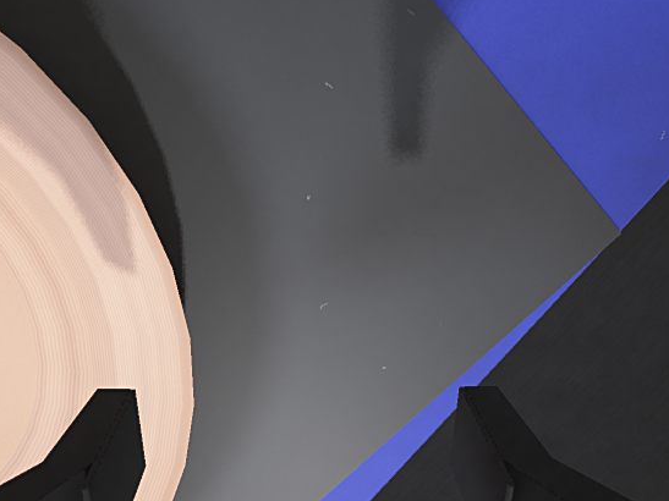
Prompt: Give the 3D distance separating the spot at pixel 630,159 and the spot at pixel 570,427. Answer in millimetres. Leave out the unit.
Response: 939

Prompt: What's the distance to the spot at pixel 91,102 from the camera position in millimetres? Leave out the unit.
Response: 144

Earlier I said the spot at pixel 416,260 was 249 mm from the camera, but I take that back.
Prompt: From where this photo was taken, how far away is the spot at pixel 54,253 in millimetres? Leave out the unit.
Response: 143

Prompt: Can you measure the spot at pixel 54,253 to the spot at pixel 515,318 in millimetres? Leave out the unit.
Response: 144

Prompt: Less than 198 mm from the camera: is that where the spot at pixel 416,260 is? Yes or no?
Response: yes

